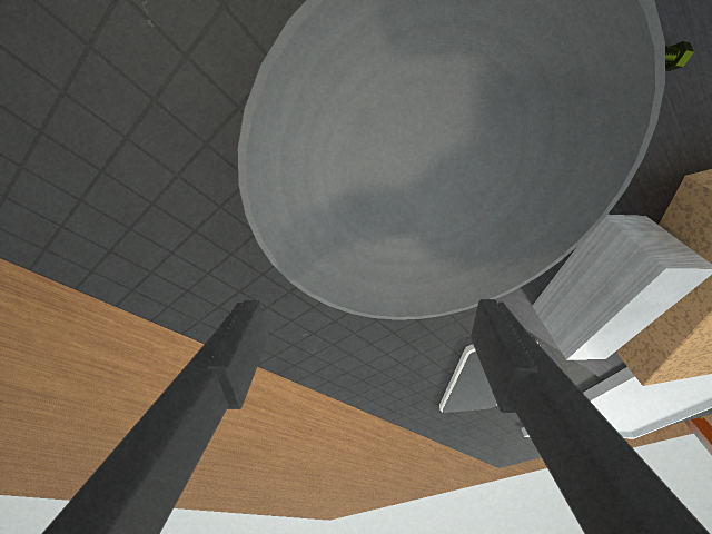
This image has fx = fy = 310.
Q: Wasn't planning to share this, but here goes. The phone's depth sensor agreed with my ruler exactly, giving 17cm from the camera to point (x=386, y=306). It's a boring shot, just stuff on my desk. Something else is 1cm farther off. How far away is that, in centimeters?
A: 18cm
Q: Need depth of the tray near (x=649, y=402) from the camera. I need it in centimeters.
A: Approximately 39cm
